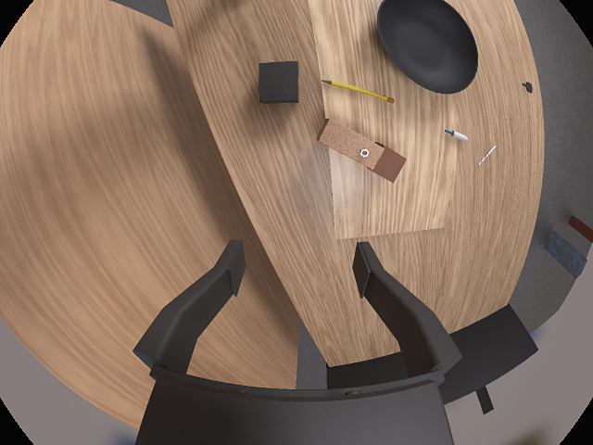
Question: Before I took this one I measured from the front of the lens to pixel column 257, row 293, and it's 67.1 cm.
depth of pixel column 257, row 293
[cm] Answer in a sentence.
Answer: The stated value is 67.1 cm.

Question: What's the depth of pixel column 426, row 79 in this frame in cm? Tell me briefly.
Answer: 26.1 cm from the camera.

